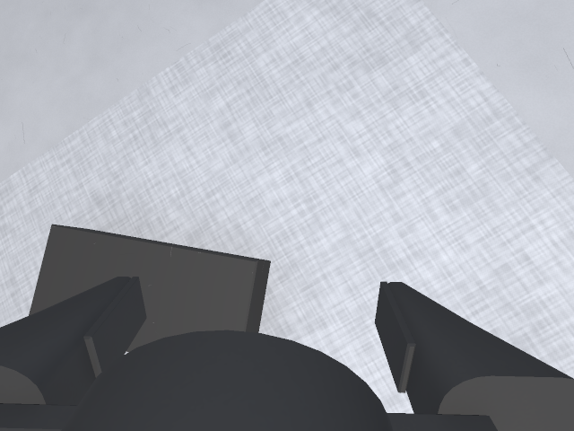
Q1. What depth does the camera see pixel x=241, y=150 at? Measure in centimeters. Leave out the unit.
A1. 19.1

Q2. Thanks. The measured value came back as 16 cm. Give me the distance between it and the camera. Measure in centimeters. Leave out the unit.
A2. 16

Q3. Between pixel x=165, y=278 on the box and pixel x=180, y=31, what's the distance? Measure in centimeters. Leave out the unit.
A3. 13.5

